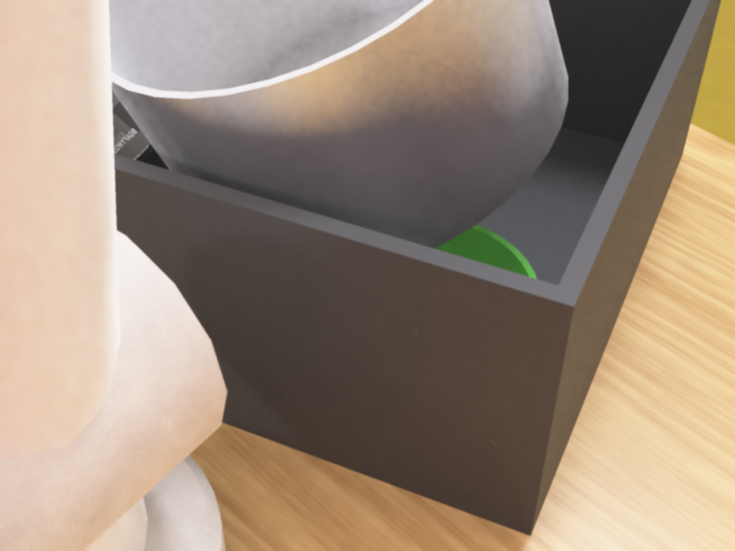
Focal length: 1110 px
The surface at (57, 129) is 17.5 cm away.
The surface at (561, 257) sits 42.6 cm from the camera.
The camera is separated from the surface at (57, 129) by 17.5 cm.
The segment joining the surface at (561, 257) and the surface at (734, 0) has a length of 148.7 cm.
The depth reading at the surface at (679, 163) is 47.5 cm.
